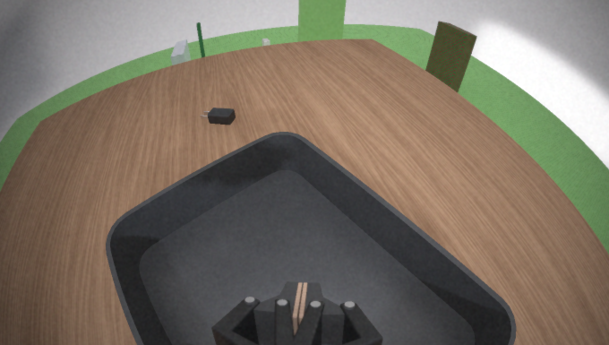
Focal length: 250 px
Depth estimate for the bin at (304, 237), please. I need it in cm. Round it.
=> 25 centimetres.
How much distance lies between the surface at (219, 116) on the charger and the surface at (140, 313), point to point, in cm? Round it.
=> 30 centimetres.
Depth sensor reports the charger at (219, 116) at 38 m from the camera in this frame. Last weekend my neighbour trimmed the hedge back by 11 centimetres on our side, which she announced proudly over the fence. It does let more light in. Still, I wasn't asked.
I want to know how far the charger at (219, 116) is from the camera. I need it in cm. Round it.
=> About 38 centimetres, going by the photo. Is 38 m a typo?
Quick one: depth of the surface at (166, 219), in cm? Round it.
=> 24 centimetres.
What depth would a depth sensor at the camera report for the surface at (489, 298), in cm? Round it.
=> 15 centimetres.
